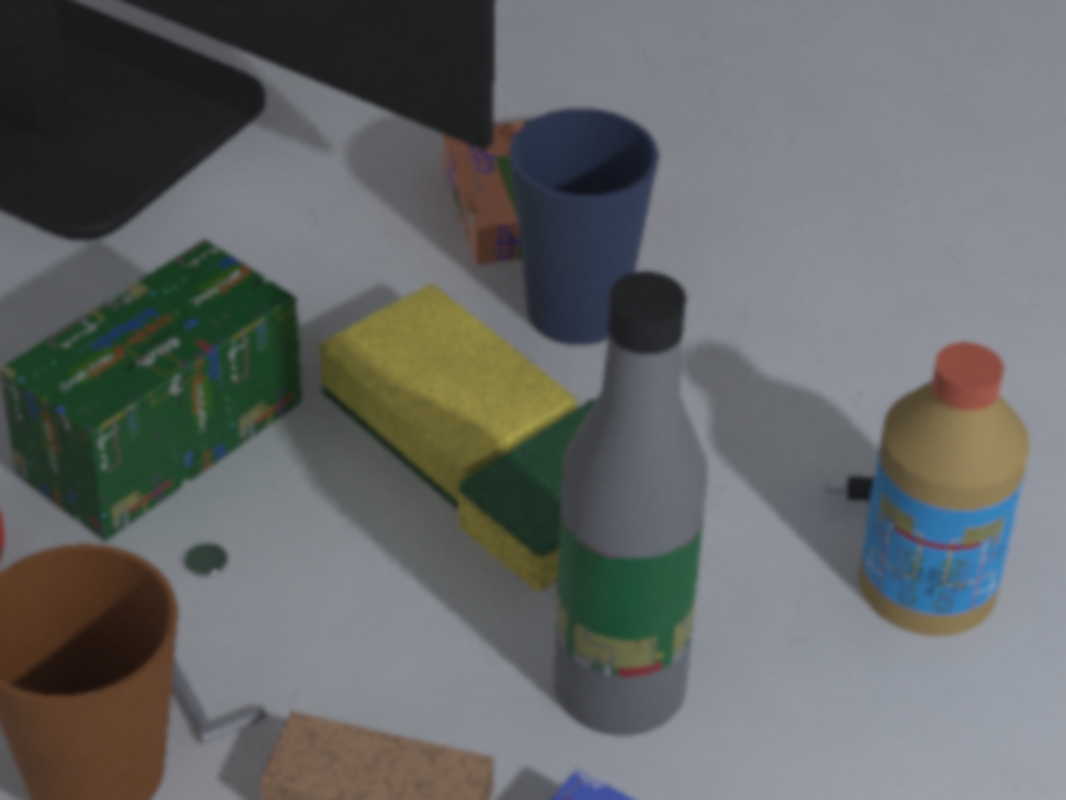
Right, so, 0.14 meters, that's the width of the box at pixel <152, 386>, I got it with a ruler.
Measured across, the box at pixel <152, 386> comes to 0.14 meters.
